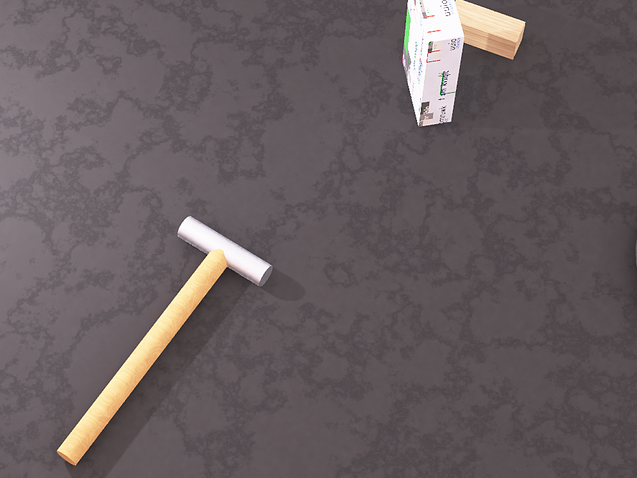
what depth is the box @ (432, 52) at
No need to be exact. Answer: 1.6 metres
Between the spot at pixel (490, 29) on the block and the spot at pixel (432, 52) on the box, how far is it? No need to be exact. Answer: 0.2 metres
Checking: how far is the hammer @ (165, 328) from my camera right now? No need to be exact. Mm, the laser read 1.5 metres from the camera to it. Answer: 1.5 metres
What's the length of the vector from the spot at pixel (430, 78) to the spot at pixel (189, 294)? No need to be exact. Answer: 0.3 metres
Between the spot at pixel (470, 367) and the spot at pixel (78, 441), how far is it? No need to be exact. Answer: 0.4 metres
